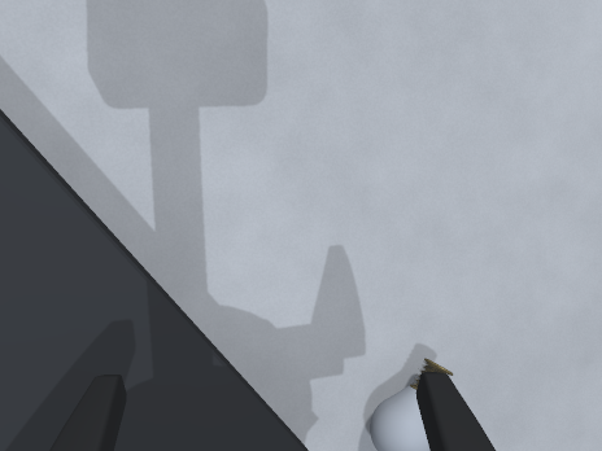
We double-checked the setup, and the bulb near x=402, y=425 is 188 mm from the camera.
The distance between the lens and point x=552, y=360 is 236 mm.
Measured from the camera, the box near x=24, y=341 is 127 mm away.
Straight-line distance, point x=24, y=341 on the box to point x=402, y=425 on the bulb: 126 mm.
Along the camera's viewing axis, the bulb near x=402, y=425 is 188 mm out.
